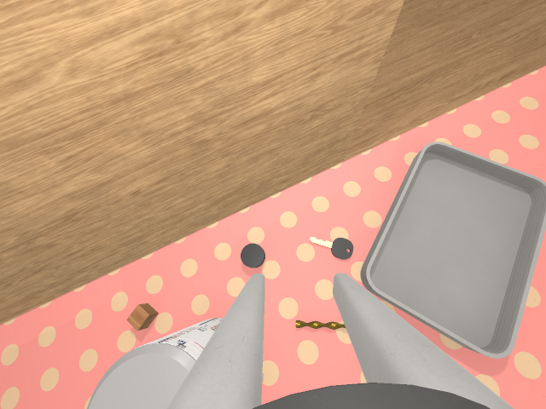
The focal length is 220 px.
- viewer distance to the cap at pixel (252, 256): 23.4 centimeters
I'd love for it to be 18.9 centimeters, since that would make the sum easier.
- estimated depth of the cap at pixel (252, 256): 23.4 centimeters
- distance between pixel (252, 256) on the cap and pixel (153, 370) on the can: 12.7 centimeters
